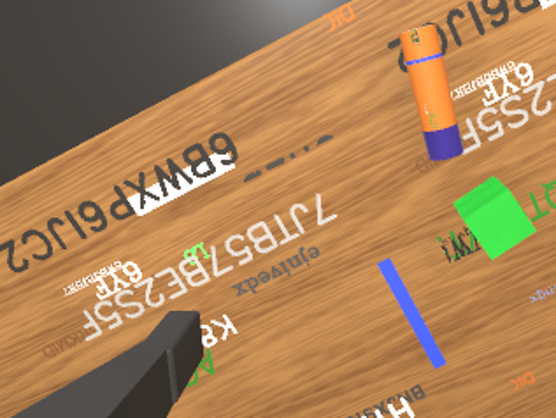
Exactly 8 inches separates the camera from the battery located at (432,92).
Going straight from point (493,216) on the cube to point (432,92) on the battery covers 2.7 inches.
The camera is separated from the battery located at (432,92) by 8 inches.
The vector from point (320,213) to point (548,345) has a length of 6.1 inches.
